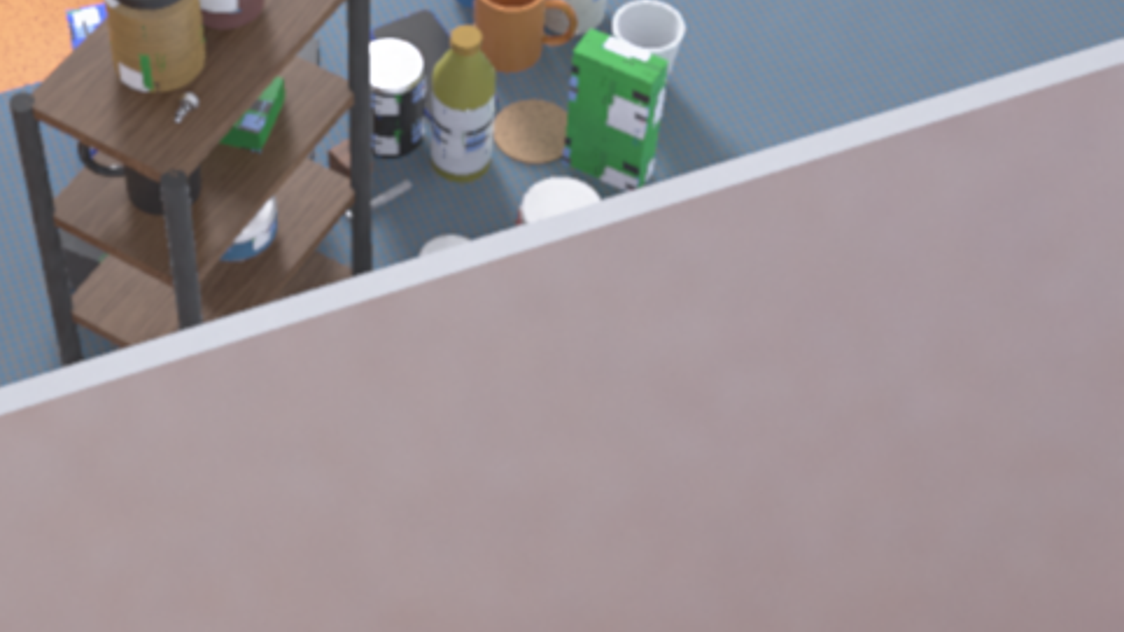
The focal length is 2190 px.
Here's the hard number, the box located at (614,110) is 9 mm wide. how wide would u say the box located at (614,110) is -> About 9 cm, going by the photo. Is 9 mm a typo?
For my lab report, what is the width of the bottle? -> around 6 cm
